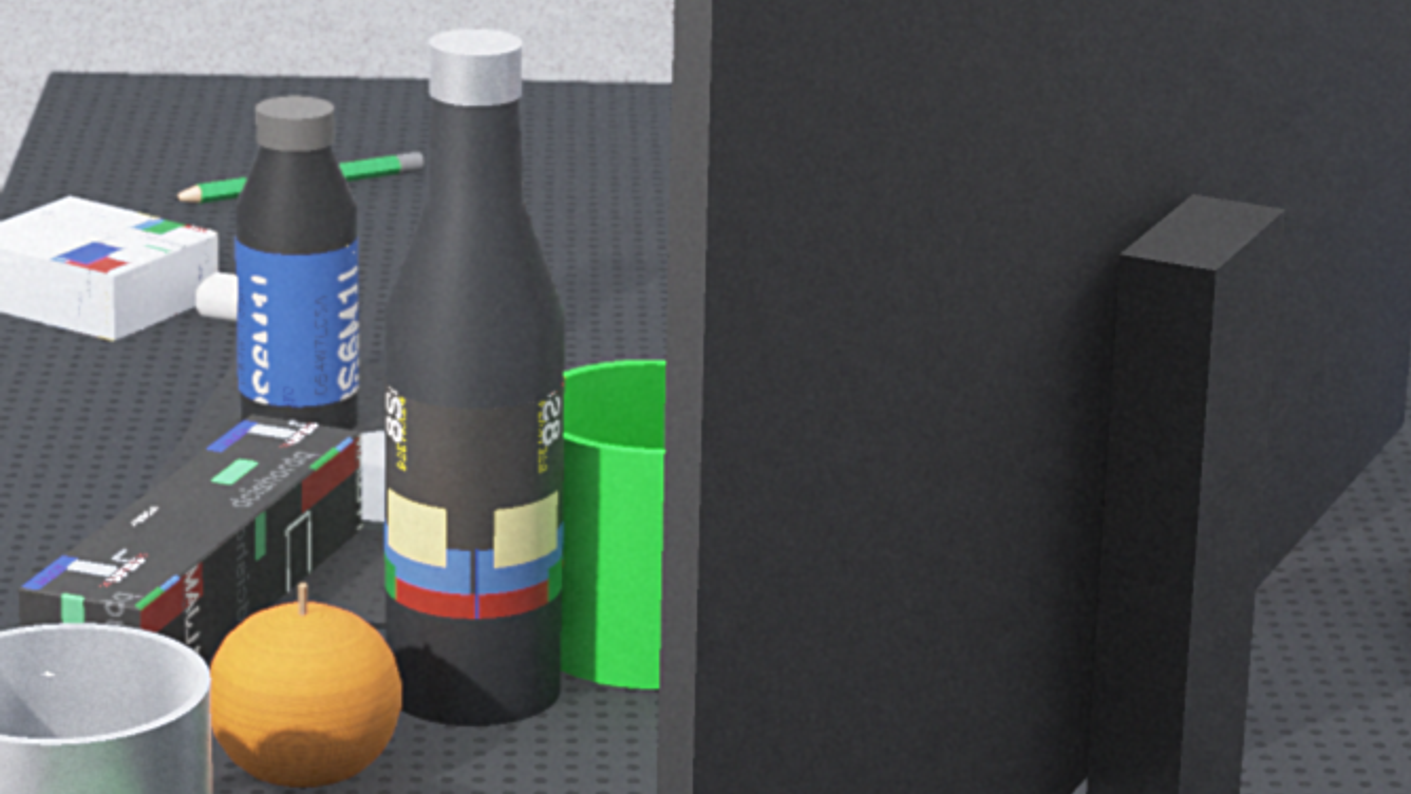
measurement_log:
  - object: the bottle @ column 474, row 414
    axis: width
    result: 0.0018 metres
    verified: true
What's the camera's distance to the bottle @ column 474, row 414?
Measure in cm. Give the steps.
0.0018 metres can't be right, so I'll go by the picture.
Physical span ~ 5.8 cm
Edges: (385, 377), (562, 377)
Apparent span = 562 - 385 = 177 px
Focal length ~ 4210 px
Distance = focal length * physical span / apparent span = 4210 * 5.8 / 177 = 138.0 cm
